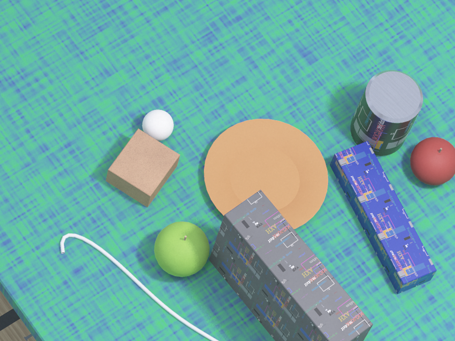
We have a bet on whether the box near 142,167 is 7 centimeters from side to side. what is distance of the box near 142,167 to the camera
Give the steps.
Actual size ≈ 6.7 cm
Edge pixels: (120, 152), (164, 182)
Size in the image = √((164 - 120)² + (182 - 152)²) = 53 px
Focal length ≈ 2080 px
Depth = focal length × actual size / size in the image = 2080 × 6.7 / 53 = 262.9 cm
